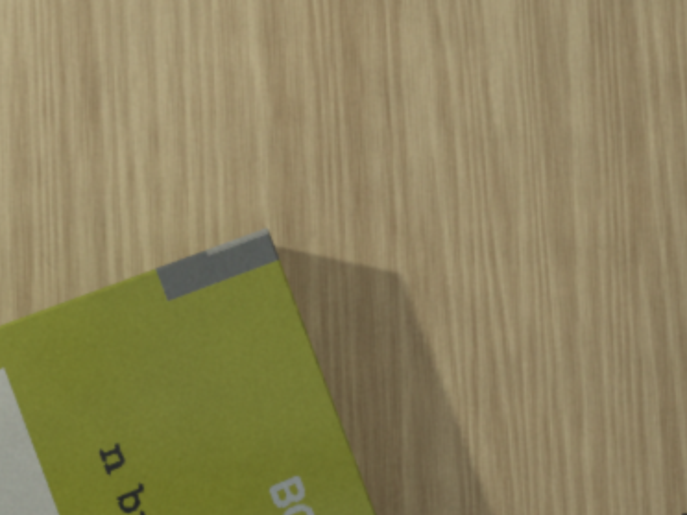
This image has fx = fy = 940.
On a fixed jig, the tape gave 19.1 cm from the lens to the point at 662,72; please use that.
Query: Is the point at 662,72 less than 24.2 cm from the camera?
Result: Yes
